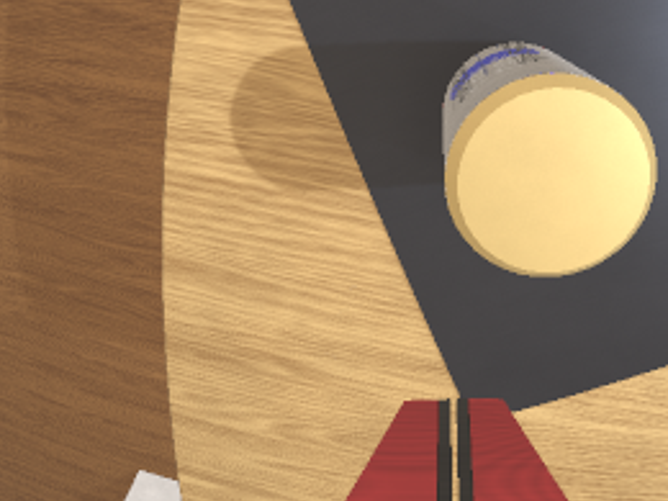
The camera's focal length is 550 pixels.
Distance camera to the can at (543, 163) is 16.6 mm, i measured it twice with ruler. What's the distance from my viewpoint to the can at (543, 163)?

It looks closer to 16.6 centimetres, so I'd double-check that 16.6 mm.

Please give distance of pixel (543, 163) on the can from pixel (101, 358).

roughly 175.6 centimetres

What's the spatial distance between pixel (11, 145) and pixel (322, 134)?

Roughly 144 centimetres.

